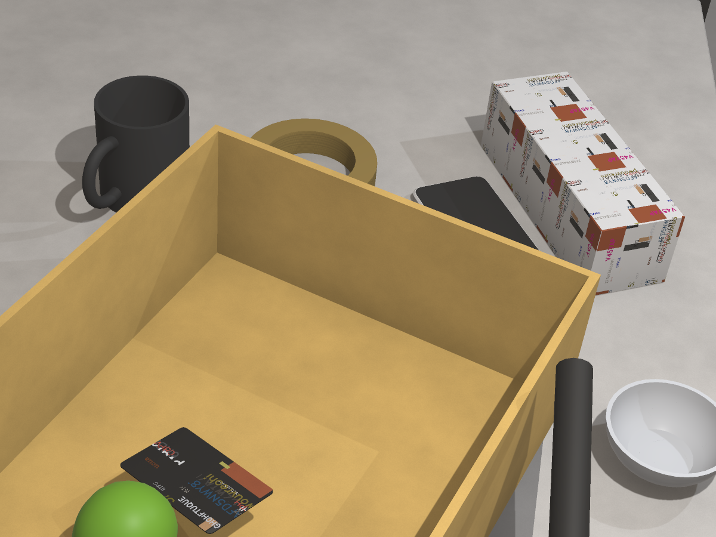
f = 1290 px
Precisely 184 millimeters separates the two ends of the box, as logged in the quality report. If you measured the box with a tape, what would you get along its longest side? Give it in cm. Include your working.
Physical span ≈ 18.4 cm (as stated)
So the length is 18.4 cm.
